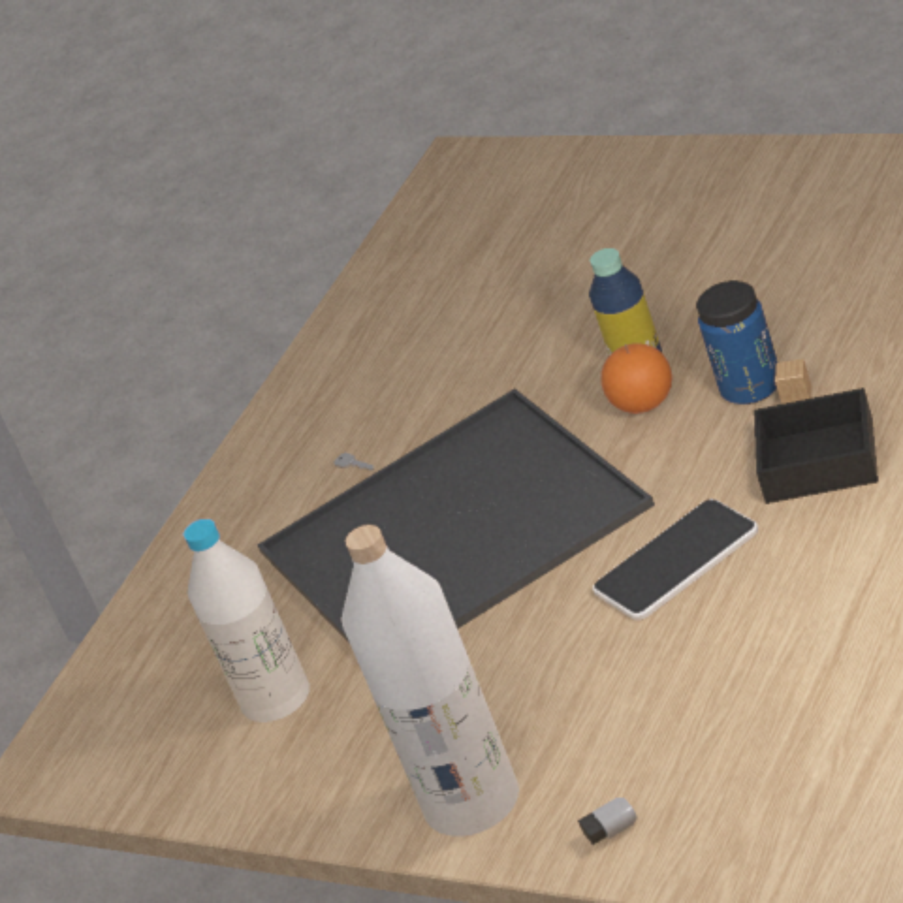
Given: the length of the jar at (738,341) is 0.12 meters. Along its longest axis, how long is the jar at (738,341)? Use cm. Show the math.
Real size ≈ 12.0 cm (from the question)
There's nothing to calculate: the length is 12.0 cm.
